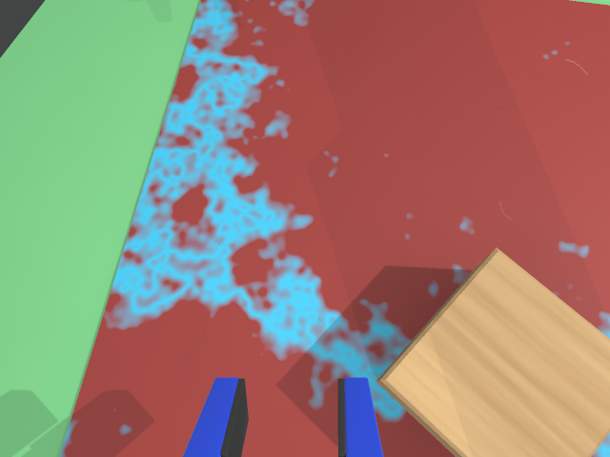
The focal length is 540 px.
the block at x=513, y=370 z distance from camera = 14.7 cm
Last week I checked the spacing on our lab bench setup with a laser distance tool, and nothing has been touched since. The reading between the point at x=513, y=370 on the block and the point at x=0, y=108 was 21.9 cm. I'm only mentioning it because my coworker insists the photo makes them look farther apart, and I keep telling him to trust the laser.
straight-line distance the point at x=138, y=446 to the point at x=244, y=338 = 4.9 cm
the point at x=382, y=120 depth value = 20.8 cm
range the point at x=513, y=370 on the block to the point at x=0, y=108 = 21.9 cm
